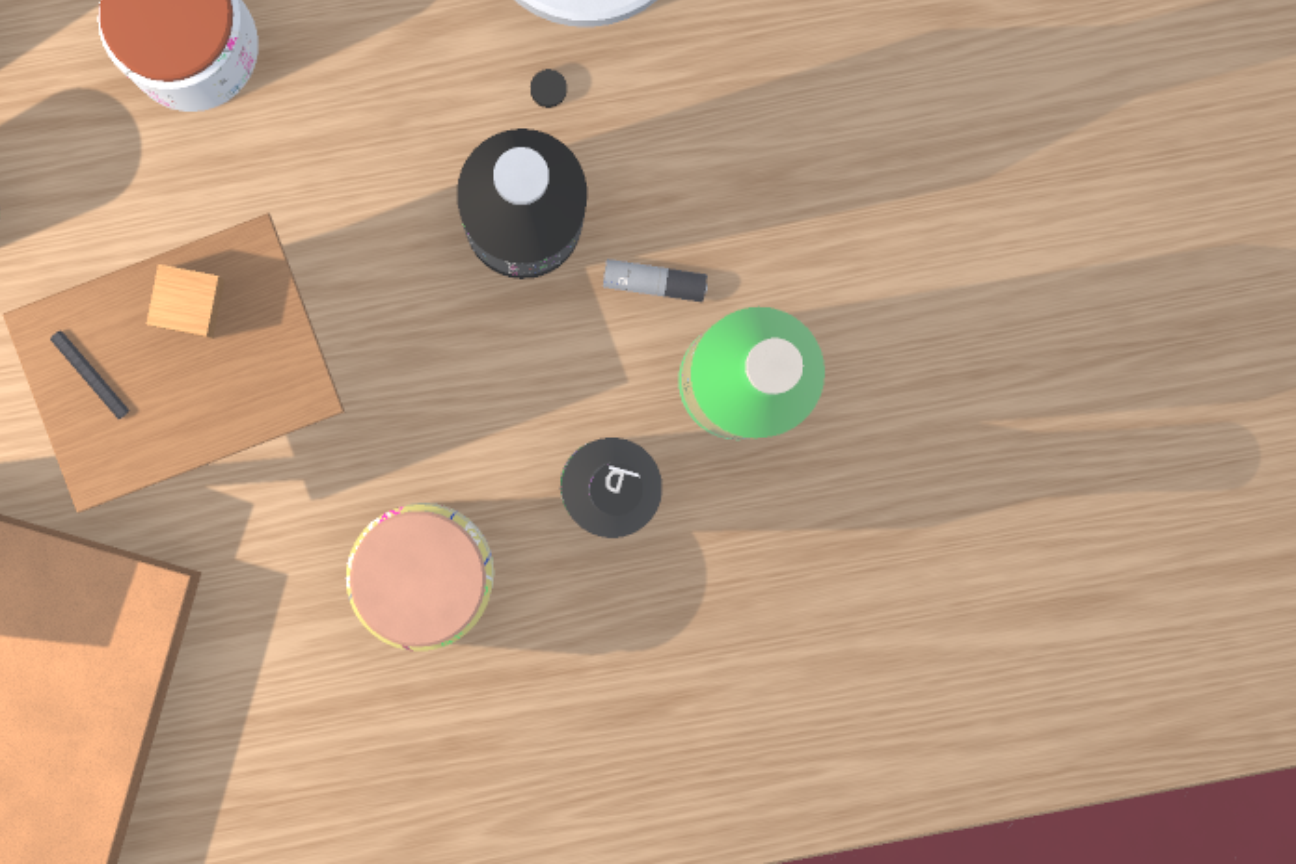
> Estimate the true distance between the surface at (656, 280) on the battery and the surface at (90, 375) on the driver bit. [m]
About 0.37 meters
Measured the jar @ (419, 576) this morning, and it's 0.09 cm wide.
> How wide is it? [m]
I think there's been a mix-up: it looks like 0.09 meters, not 0.09 cm.
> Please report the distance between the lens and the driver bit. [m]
About 1.76 meters
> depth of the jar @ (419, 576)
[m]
About 1.79 meters
